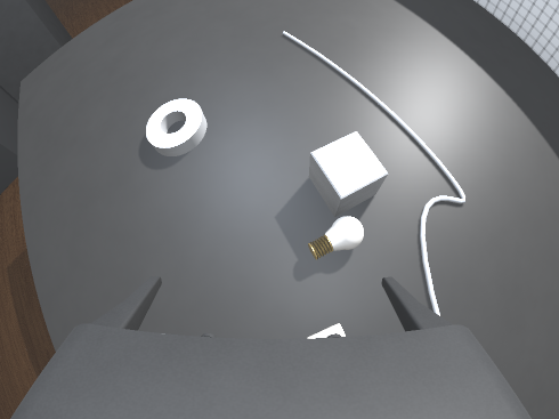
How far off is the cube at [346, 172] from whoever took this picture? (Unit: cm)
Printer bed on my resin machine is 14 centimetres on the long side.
23.6
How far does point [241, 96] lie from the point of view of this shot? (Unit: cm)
33.3
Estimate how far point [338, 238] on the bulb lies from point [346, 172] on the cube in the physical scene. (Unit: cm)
5.5
